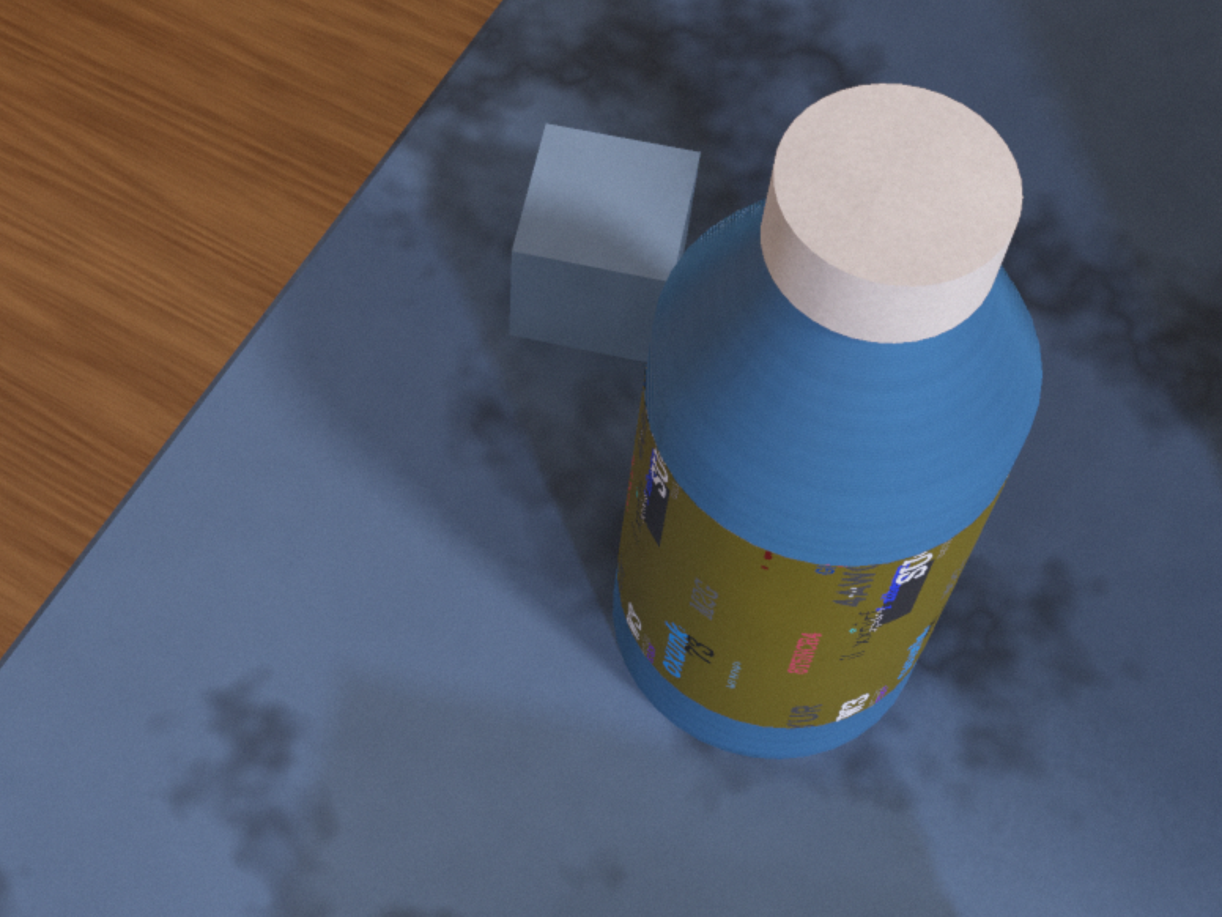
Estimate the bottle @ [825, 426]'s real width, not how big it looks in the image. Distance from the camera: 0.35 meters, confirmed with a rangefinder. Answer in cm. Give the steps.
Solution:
Distance = 35.0 cm (your figure)
Endpoints: (650, 335), (994, 500)
Size in the image = sqrt((994 - 650)**2 + (500 - 335)**2) = 382 px
Focal length ~ 2060 px
Physical size = distance * size in the image / focal length = 35.0 * 382 / 2060 = 6.5 cm
